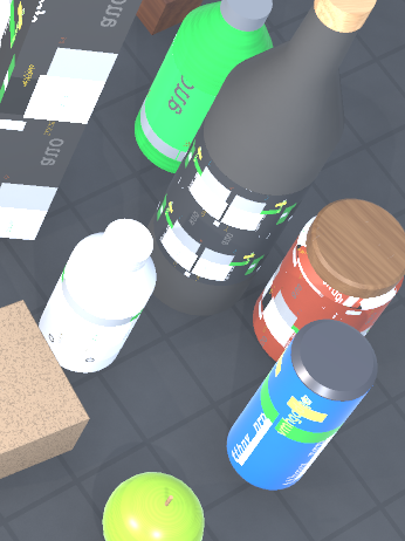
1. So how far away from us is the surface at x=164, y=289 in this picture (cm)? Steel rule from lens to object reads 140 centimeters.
140 centimeters.
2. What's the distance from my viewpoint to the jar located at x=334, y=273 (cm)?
132 centimeters.
